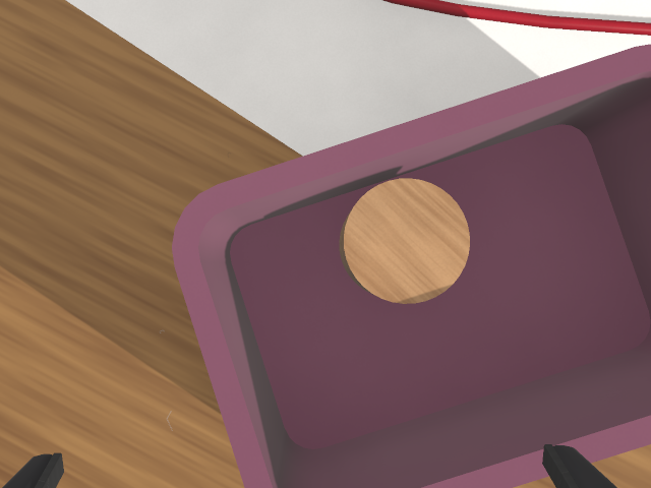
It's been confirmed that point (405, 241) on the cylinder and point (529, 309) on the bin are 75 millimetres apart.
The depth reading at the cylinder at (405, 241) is 244 millimetres.
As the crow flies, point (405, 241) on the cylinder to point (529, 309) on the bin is 75 millimetres.
